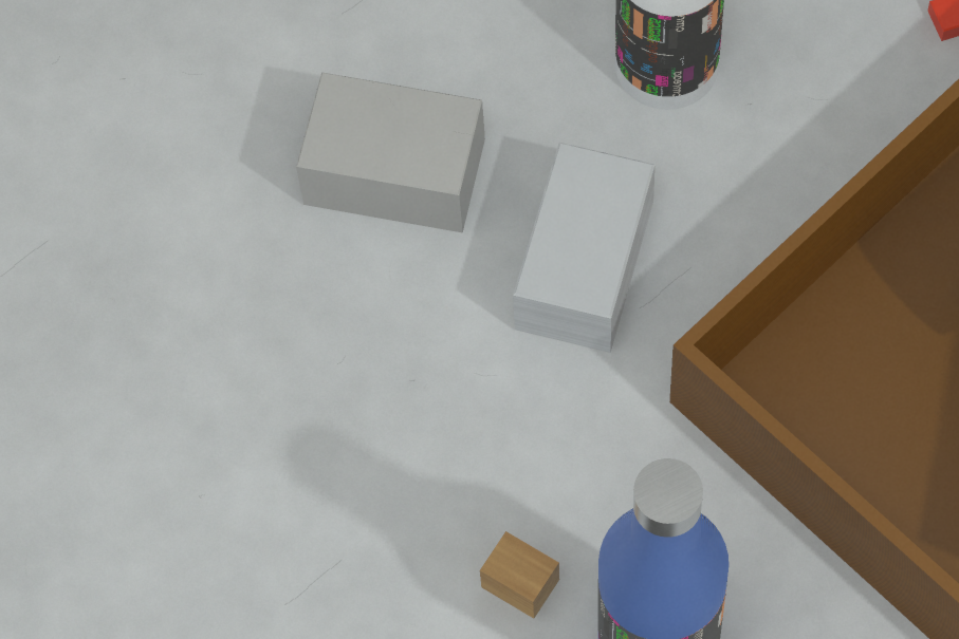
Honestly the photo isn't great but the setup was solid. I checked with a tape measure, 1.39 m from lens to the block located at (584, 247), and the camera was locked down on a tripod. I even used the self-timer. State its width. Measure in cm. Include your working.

Distance from the camera: about 139.0 cm (your figure)
Edge pixels: (531, 231), (635, 261)
Size in pixels = sqrt((635 - 531)^2 + (261 - 231)^2) = 108 px
Focal length: about 2940 px
Actual size = distance from the camera * size in pixels / focal length = 139.0 * 108 / 2940 = 5.1 cm
